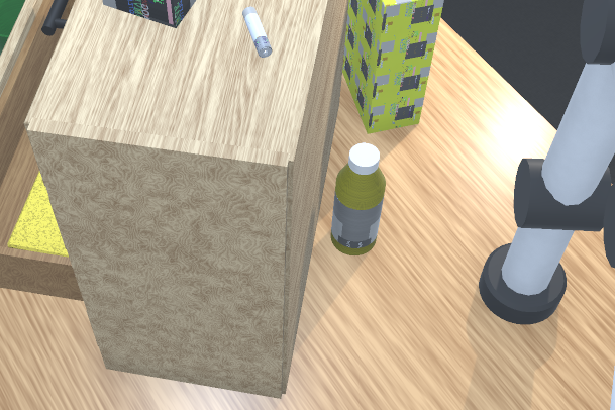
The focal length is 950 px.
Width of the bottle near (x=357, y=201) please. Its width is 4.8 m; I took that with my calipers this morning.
About 4.8 cm, going by the photo. Is 4.8 m a typo?

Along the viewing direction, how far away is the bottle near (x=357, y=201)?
~96 cm

